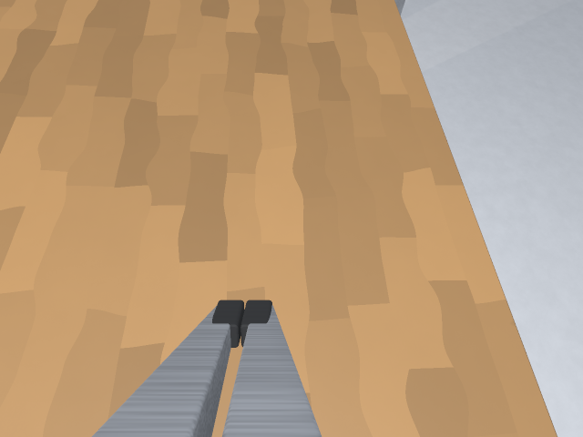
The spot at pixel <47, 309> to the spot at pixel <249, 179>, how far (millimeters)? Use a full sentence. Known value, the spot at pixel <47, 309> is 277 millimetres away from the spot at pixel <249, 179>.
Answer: Taking depth into account, the spot at pixel <47, 309> and the spot at pixel <249, 179> are 277 millimetres apart.
